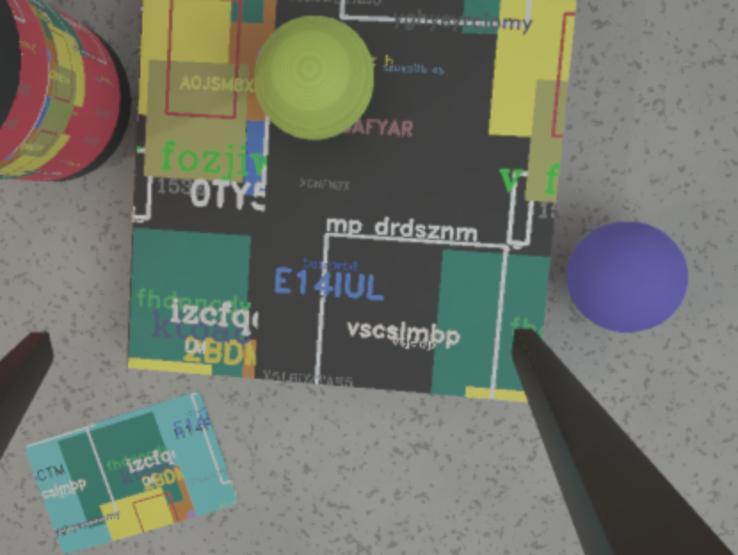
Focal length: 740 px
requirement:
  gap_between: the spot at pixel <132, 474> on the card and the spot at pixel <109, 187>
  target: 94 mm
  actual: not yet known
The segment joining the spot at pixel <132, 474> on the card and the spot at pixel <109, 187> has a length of 128 mm.
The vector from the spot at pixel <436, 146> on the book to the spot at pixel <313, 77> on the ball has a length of 65 mm.
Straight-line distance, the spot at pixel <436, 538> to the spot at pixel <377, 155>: 168 mm.
